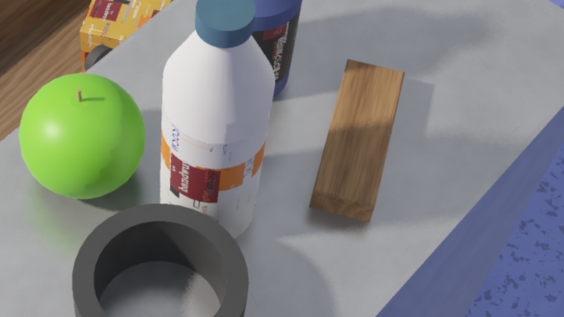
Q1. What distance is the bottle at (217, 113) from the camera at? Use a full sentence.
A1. The range from the camera to the bottle at (217, 113) is 0.571 metres.

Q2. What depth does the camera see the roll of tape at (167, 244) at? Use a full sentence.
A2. The roll of tape at (167, 244) sits 0.657 metres from the camera.

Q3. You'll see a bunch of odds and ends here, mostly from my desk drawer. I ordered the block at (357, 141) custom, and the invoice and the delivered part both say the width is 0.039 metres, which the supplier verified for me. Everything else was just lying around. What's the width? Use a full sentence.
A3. The span of the block at (357, 141) from edge to edge is 0.039 metres.

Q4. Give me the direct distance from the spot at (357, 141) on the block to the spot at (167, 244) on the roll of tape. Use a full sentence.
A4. A string stretched from the spot at (357, 141) on the block to the spot at (167, 244) on the roll of tape would measure 0.147 metres.

